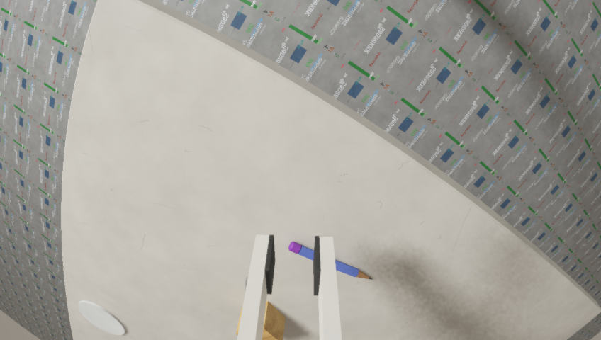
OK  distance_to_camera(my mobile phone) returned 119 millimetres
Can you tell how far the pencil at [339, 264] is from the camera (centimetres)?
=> 27
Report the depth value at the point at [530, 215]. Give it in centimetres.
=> 117.1
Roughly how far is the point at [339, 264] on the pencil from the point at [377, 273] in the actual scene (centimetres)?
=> 4.6
